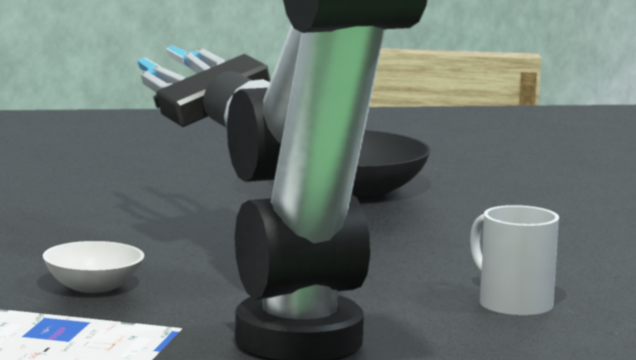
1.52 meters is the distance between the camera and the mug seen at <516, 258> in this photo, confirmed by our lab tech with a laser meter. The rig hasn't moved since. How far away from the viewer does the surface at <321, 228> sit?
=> 1.39 meters
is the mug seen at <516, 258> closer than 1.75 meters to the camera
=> Yep
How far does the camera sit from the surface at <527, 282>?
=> 1.52 meters
